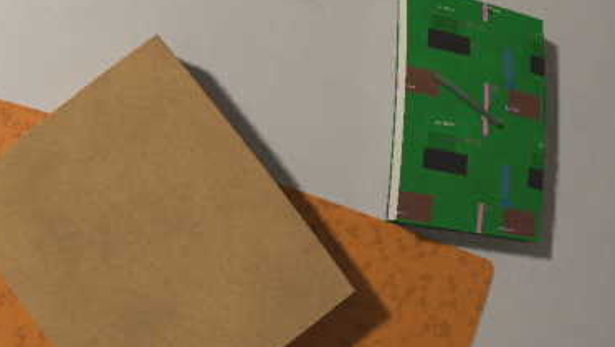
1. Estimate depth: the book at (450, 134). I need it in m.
About 0.449 m.
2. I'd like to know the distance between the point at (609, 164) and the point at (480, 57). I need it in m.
About 0.183 m.
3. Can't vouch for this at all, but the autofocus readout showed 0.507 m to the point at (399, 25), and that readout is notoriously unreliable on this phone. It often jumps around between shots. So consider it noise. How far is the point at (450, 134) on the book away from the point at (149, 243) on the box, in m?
About 0.251 m.
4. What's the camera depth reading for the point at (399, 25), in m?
About 0.476 m.
